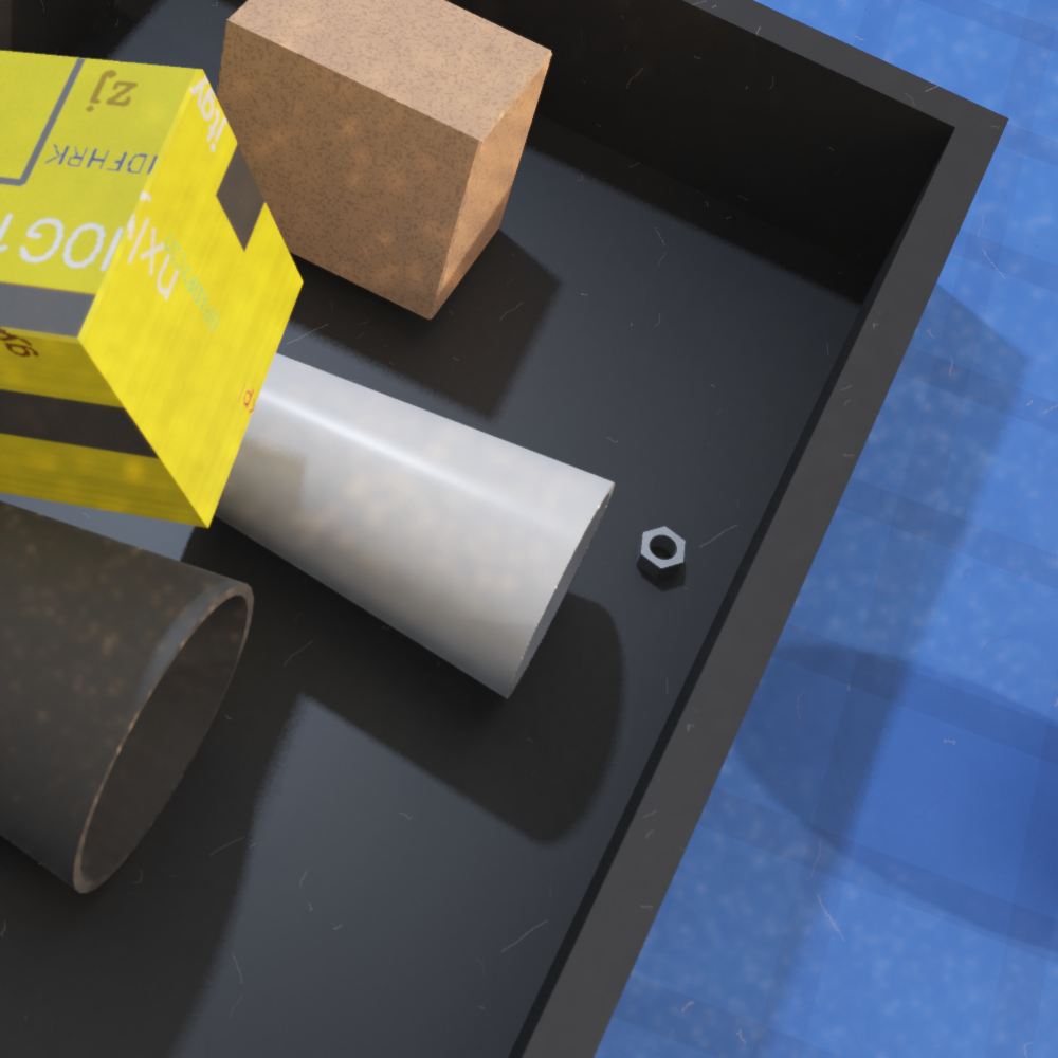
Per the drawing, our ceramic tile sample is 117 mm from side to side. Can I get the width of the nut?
13 mm wide.
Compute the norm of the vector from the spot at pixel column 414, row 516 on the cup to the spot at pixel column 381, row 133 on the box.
123 mm
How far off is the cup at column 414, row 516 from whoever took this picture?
Maybe 461 mm.
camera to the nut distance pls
Depth: 535 mm.
